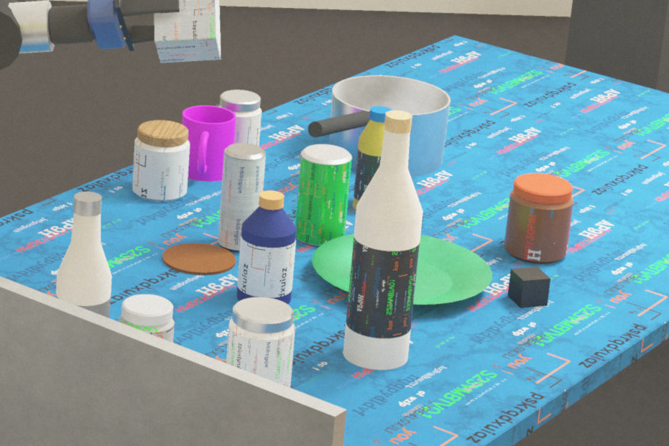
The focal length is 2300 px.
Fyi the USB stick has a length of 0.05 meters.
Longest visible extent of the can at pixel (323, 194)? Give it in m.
0.13 meters.

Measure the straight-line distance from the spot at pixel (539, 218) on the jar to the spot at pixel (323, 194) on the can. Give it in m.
0.28 meters.

